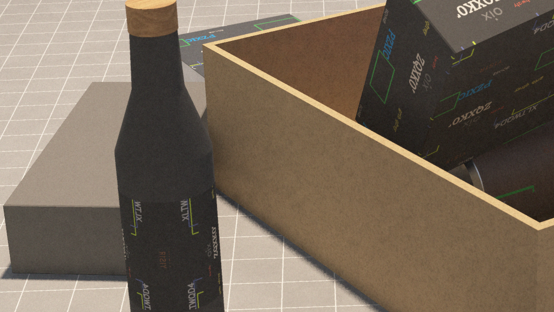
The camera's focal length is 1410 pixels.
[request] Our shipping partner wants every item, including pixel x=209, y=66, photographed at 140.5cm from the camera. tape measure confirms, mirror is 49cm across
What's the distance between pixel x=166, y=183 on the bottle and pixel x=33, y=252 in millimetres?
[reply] Approximately 208 mm.
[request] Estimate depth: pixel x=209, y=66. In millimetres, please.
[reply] Approximately 1095 mm.
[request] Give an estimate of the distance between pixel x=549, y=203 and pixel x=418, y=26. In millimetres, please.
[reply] Approximately 225 mm.
